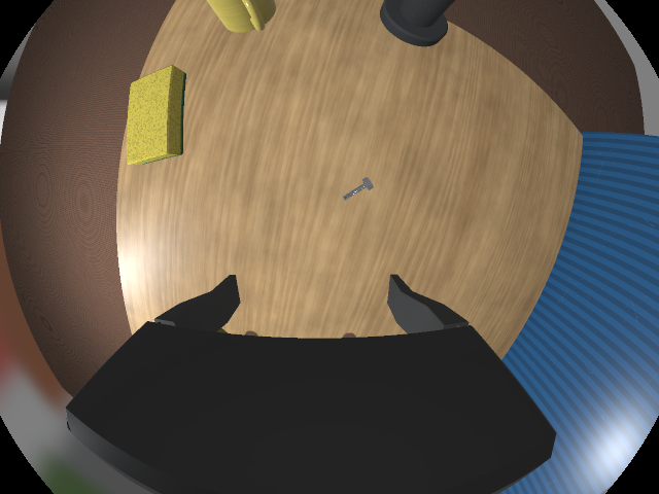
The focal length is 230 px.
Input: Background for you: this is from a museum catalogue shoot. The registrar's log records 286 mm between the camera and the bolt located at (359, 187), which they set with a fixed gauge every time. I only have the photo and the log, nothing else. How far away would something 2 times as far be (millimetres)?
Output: 572
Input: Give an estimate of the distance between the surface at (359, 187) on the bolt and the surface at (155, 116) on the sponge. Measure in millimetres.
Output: 298
